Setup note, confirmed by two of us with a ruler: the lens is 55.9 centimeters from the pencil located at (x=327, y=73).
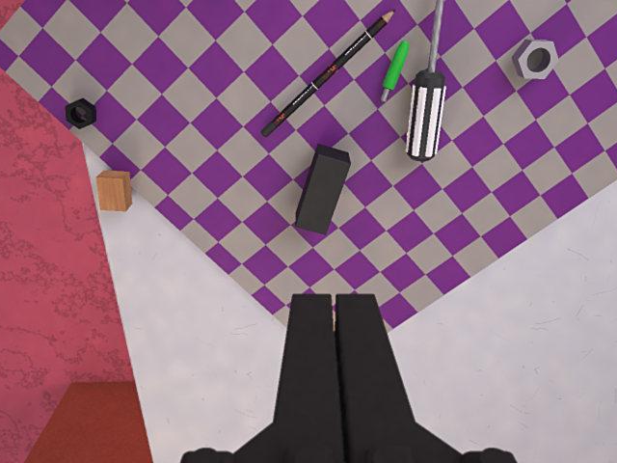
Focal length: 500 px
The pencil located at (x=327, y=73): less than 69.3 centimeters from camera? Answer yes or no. yes
